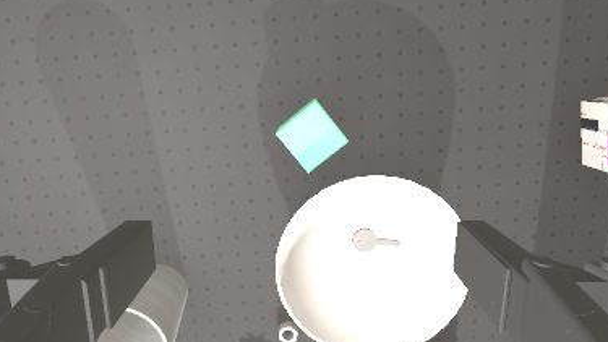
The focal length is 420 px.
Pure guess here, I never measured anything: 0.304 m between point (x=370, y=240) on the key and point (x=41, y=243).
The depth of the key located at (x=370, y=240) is 0.424 m.
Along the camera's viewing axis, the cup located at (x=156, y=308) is 0.355 m out.
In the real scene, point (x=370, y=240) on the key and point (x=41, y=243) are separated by 0.341 m, point to point.
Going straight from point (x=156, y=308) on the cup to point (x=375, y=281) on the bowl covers 0.215 m.
